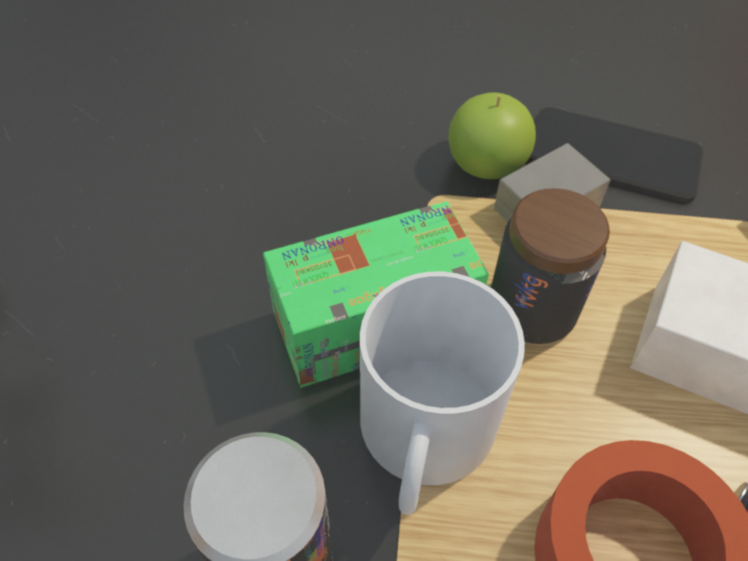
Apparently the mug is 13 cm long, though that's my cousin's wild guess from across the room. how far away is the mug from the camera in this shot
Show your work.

Actual size ~ 13.6 cm
Opposite edges: (442, 272), (442, 483)
Size in the image = 483 - 272 = 211 px
Focal length ~ 740 px
Distance = focal length * actual size / size in the image = 740 * 13.6 / 211 = 47.7 cm
